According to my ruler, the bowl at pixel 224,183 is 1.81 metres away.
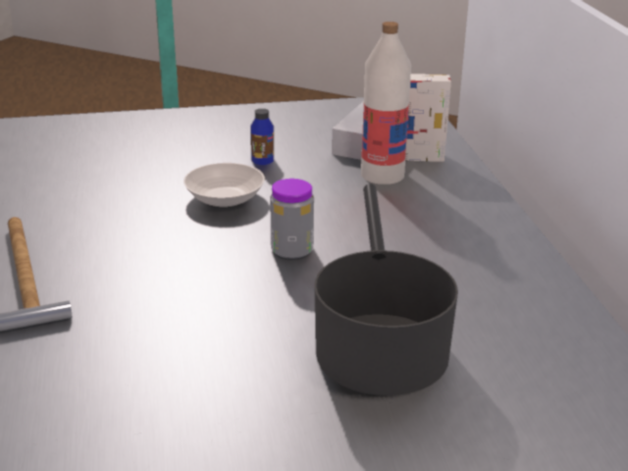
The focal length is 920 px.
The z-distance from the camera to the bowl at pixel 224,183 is 1.81 metres.
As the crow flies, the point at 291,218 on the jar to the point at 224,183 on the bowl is 0.32 metres.
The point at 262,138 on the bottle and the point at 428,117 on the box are 0.34 metres apart.
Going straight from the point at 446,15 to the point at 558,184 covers 2.53 metres.
